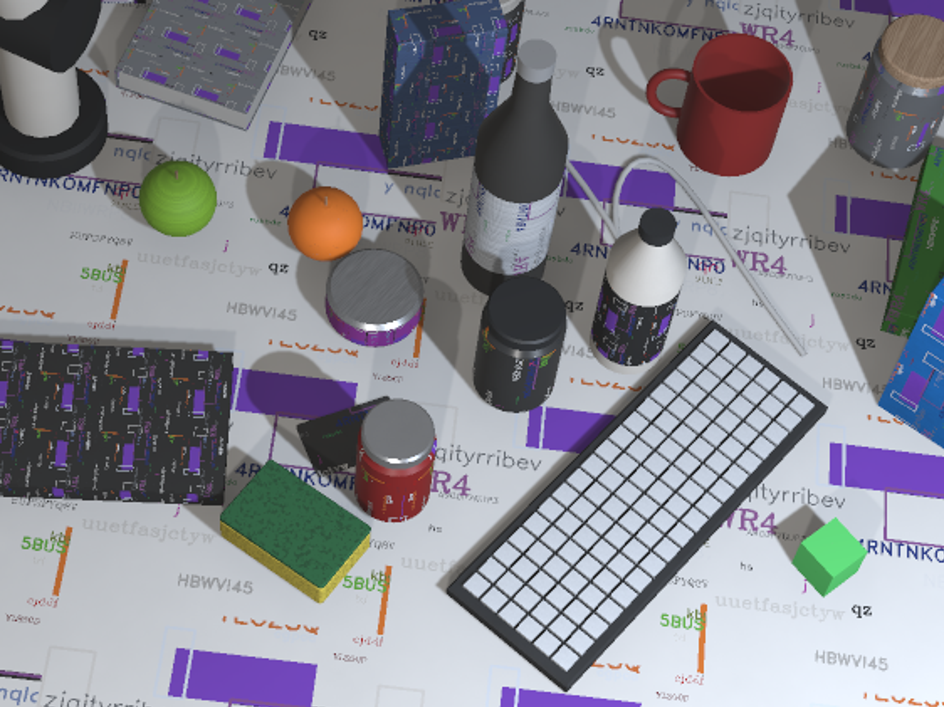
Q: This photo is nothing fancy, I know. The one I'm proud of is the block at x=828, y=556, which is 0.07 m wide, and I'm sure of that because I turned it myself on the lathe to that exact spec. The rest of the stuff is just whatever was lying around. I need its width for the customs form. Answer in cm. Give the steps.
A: True span: about 7.0 cm (as stated)
No estimate is needed, so the answer is 7.0 cm.
